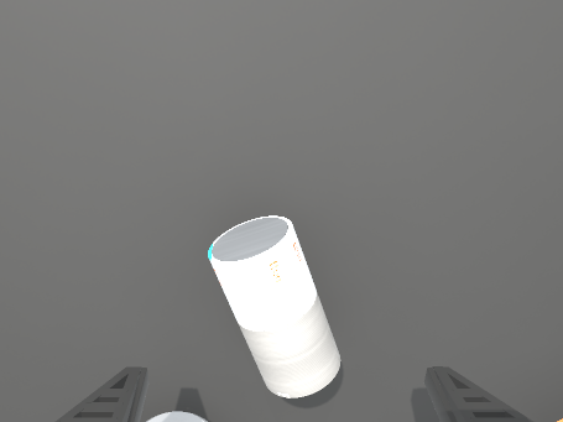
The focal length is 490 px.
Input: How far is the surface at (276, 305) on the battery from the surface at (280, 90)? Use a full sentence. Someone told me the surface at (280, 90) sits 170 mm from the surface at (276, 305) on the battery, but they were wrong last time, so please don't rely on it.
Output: Going straight from the surface at (276, 305) on the battery to the surface at (280, 90) covers 60 mm.
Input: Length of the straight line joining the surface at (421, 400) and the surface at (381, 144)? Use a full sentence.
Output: As the crow flies, the surface at (421, 400) to the surface at (381, 144) is 101 mm.
